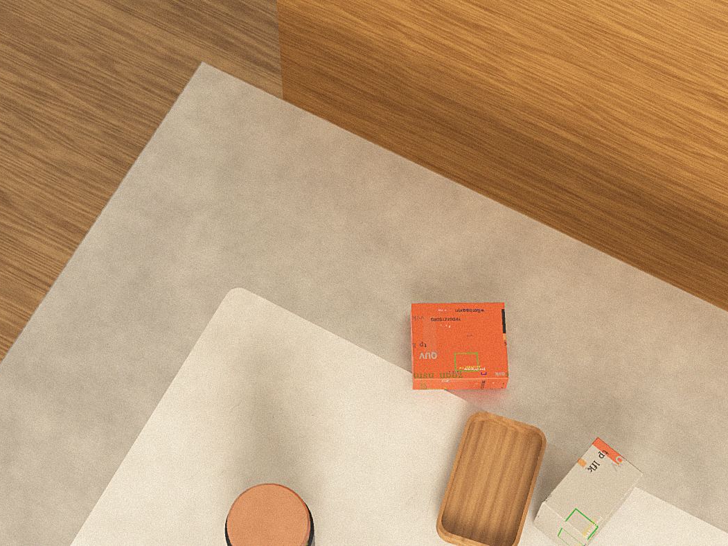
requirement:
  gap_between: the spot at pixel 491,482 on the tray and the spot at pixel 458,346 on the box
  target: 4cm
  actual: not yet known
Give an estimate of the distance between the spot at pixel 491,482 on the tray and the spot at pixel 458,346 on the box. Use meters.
0.13
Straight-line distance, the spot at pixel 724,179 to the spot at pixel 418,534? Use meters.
0.5
